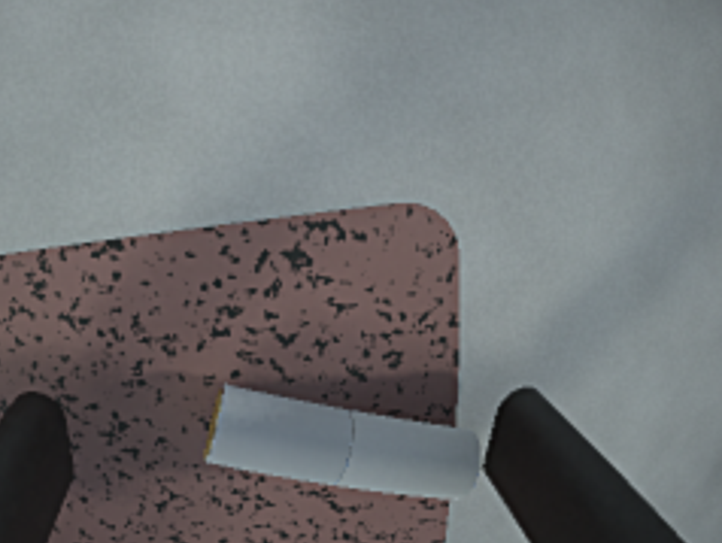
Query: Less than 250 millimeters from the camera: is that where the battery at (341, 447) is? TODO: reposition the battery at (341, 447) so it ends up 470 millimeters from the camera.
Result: Yes
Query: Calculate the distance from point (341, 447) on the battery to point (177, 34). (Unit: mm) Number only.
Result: 74
